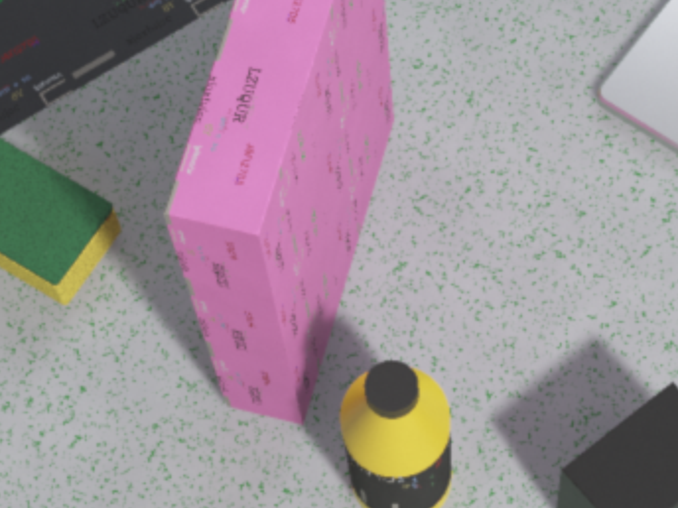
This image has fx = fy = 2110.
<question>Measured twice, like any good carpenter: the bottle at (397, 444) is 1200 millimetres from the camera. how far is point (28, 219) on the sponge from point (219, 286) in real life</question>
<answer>260 millimetres.</answer>
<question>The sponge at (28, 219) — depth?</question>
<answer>1375 millimetres.</answer>
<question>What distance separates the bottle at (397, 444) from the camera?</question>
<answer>1200 millimetres.</answer>
